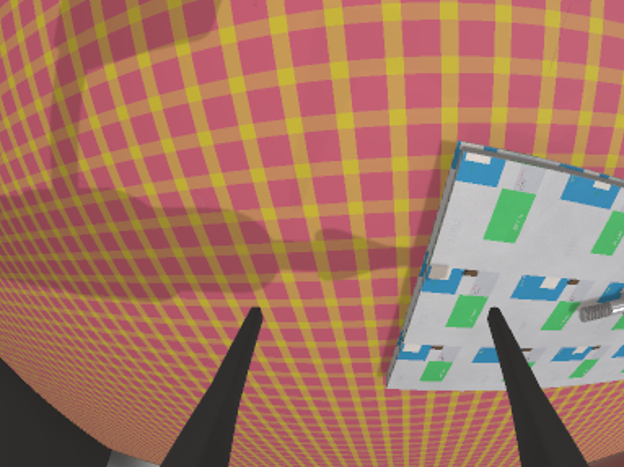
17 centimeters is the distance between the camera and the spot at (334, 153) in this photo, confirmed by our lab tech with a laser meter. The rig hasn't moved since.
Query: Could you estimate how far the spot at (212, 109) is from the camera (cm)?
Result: It's 16.5 centimeters away.
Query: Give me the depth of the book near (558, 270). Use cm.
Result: It's 17.3 centimeters away.
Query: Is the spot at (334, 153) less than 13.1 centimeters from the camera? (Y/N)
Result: N
